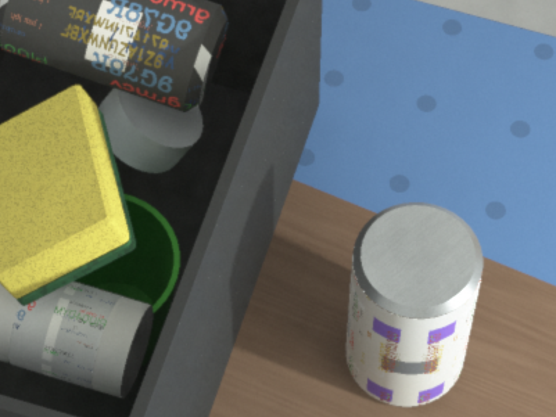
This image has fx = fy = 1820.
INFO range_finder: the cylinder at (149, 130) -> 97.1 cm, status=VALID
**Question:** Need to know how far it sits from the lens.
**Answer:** Based on your figure, 97.1 cm.

